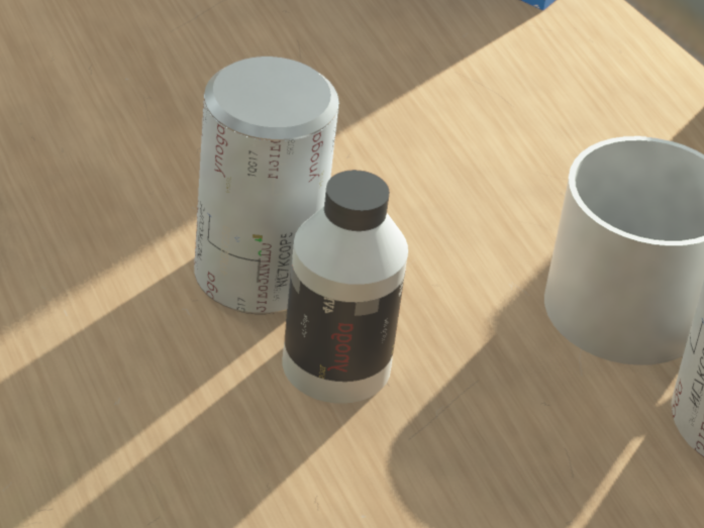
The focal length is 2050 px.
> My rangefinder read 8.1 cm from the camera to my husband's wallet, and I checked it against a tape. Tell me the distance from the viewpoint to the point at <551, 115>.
About 121.4 cm
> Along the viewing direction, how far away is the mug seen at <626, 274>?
About 102 cm
